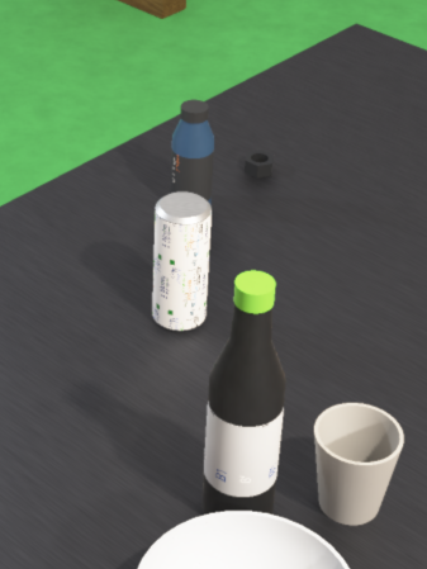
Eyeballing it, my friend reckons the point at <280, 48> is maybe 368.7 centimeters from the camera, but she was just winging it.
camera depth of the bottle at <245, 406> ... 99.9 centimeters
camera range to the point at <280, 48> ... 381.6 centimeters
